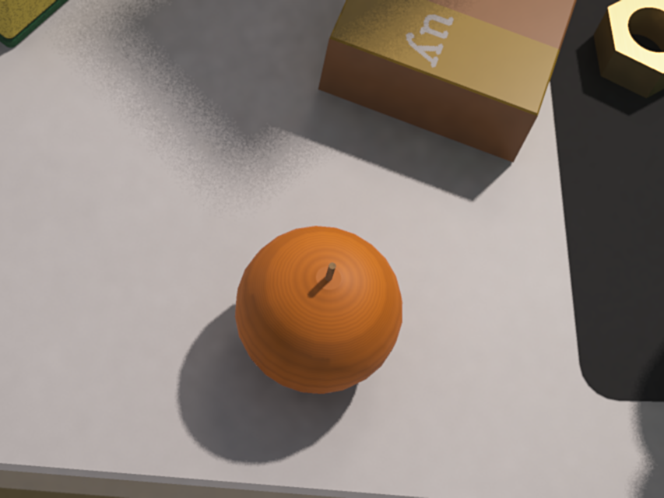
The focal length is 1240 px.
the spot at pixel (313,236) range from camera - 44 cm
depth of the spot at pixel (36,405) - 45 cm
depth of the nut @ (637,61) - 53 cm
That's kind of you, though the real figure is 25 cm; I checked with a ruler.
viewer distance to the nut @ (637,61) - 25 cm
